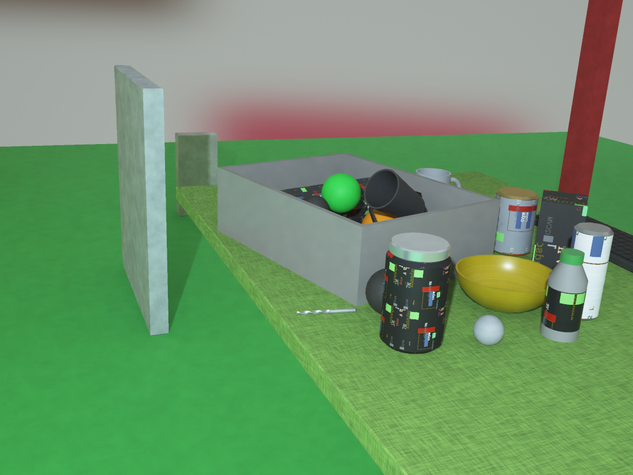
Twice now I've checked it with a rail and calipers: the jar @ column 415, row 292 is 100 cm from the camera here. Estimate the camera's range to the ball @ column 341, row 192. 135 cm
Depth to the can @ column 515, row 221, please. 143.9 cm
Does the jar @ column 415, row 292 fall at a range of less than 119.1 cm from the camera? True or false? true
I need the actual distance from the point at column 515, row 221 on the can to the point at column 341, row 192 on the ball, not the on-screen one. 37.4 cm
